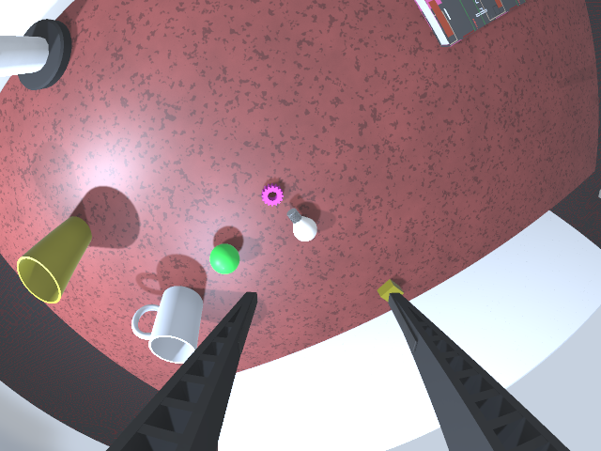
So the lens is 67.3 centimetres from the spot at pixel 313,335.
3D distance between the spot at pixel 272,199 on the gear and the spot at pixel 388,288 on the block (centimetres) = 33.9
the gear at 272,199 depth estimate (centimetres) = 45.7
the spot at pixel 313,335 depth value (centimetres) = 67.3
